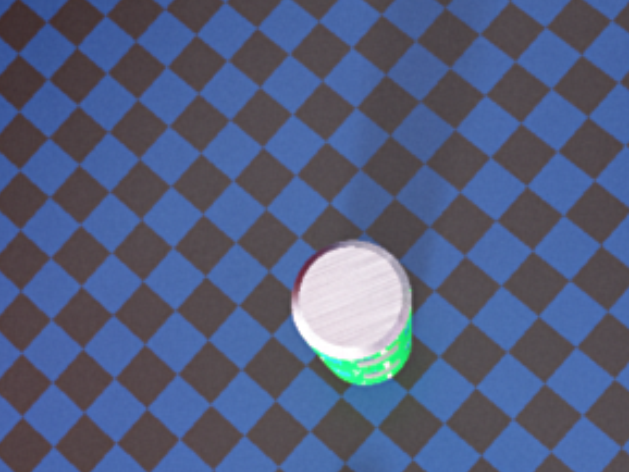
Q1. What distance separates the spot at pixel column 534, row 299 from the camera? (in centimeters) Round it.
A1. 51 cm.

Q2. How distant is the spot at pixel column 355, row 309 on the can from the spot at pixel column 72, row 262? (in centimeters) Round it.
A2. 23 cm.

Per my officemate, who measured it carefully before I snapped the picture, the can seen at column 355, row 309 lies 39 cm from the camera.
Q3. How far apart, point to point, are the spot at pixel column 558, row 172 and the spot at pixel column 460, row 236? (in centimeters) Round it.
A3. 7 cm.

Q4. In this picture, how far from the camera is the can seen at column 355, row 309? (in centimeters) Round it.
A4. 39 cm.

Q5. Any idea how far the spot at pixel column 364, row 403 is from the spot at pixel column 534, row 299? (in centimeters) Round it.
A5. 12 cm.

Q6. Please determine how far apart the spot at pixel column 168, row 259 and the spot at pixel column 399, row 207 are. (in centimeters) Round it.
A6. 14 cm.

